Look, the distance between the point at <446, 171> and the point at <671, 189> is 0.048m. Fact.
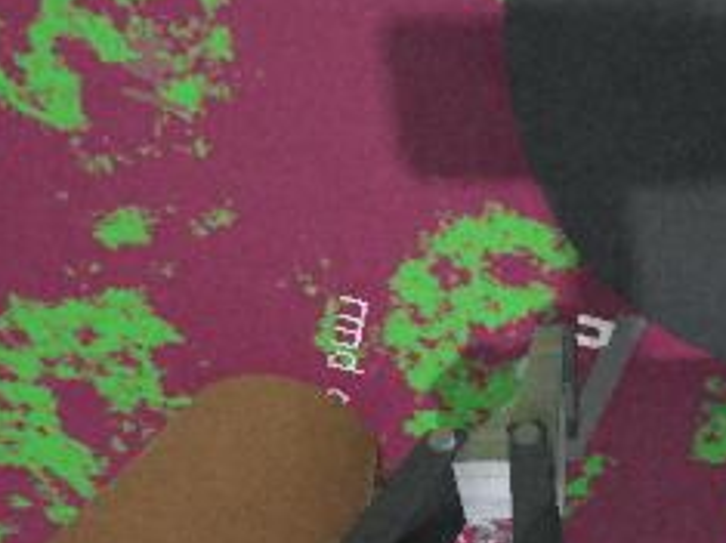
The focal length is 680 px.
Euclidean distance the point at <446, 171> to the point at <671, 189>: 0.048m
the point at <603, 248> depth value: 0.129m
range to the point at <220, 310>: 0.186m
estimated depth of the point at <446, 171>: 0.148m
